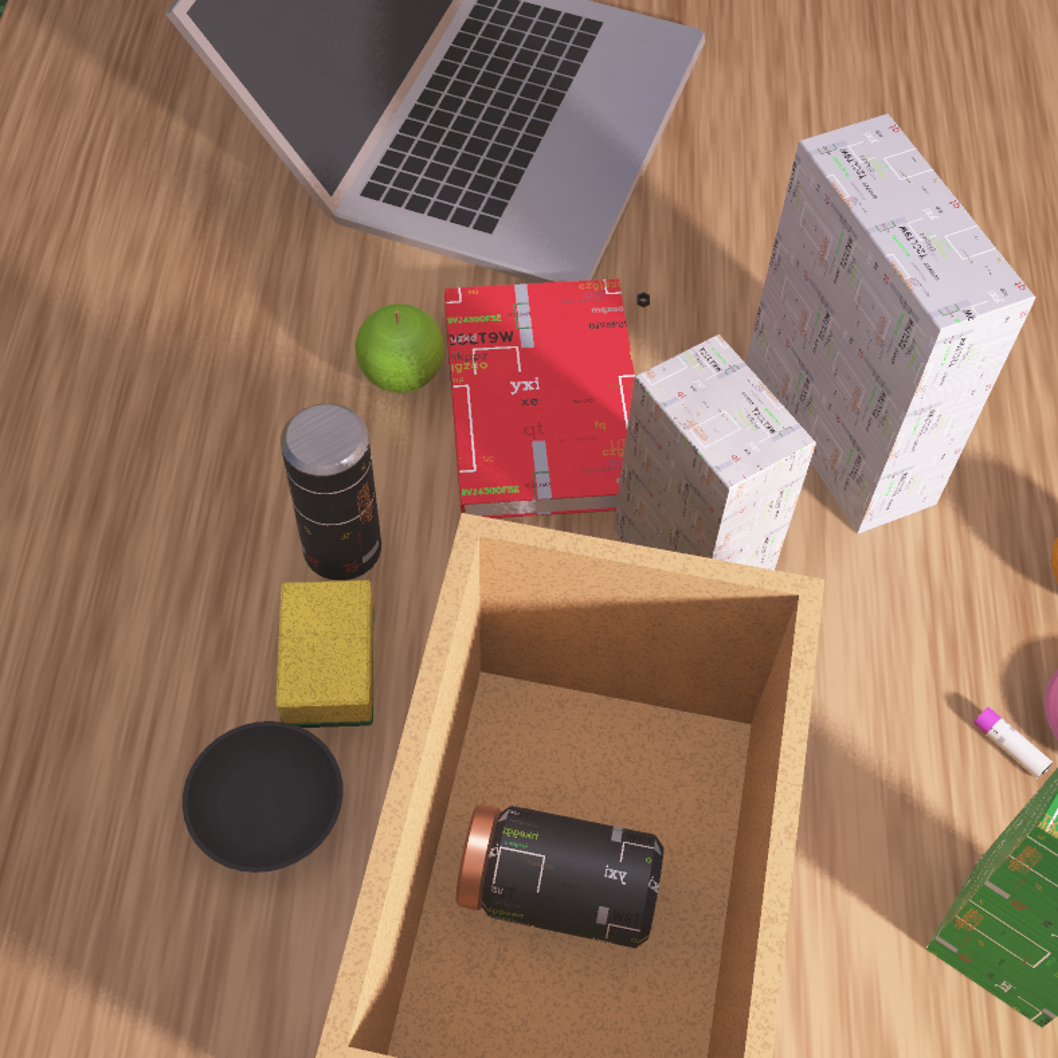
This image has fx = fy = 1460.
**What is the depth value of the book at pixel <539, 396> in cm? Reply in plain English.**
The distance from the camera to the book at pixel <539, 396> is 103.3 centimetres.

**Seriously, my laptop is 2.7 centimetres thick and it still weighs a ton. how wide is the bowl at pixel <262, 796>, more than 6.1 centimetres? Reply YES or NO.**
YES

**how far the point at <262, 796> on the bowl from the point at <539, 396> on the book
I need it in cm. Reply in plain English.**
Measured in 3D, the distance from the point at <262, 796> on the bowl to the point at <539, 396> on the book is 34.1 centimetres.

